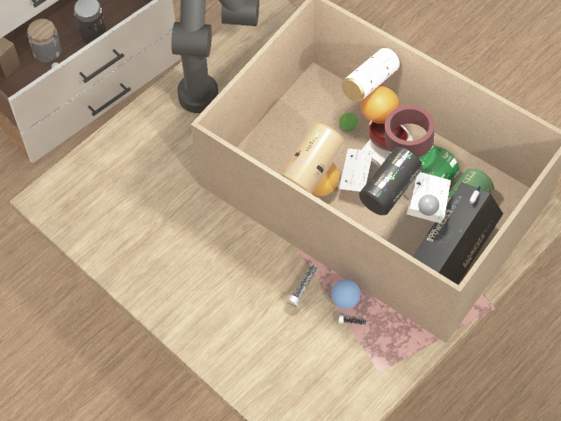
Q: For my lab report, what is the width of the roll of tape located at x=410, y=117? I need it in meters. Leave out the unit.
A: 0.09
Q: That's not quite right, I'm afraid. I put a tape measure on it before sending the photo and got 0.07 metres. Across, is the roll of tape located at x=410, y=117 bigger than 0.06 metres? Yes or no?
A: yes
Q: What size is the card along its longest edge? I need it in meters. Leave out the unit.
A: 0.06
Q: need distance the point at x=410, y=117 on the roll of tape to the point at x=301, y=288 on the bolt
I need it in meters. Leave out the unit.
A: 0.3
